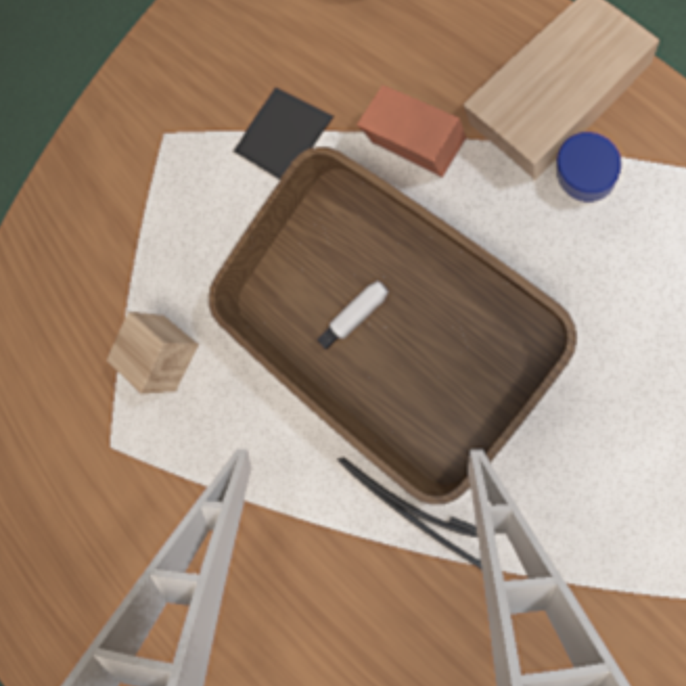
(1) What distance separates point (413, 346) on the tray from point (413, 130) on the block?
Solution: around 12.4 centimeters
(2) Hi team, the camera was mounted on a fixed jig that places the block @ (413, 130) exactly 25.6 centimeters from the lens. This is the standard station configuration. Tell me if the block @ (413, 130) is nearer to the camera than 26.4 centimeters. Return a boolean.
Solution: true
